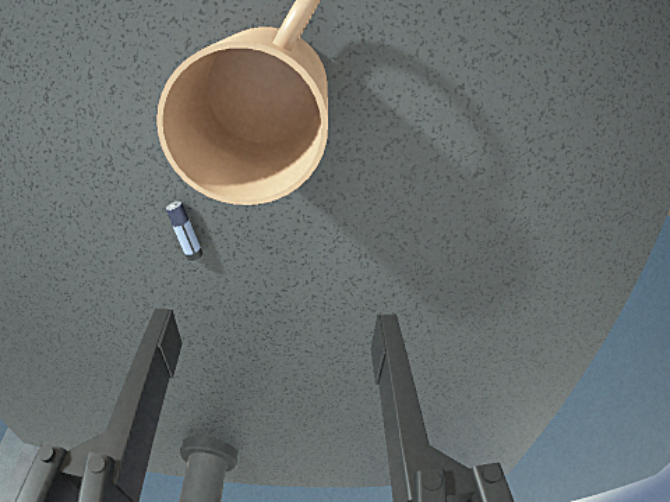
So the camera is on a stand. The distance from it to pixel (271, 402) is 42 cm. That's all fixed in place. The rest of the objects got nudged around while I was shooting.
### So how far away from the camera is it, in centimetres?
42 cm

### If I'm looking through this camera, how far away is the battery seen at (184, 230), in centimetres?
27.5 cm

